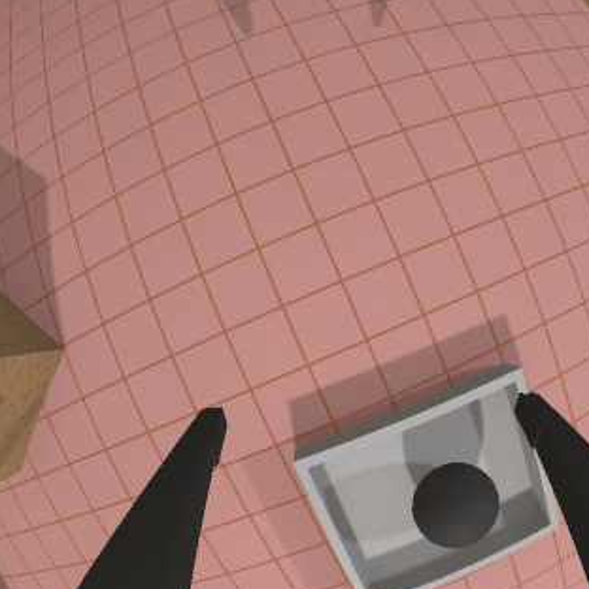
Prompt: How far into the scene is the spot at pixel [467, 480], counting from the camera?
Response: The depth is 8 inches.

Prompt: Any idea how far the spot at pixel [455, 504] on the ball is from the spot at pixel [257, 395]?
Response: 6 inches or so.

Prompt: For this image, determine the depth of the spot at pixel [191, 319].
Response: Its depth is about 10 inches.

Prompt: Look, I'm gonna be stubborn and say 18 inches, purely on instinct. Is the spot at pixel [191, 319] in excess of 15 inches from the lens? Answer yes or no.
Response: no

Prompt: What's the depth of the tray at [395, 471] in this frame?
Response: It's about 10 inches away.

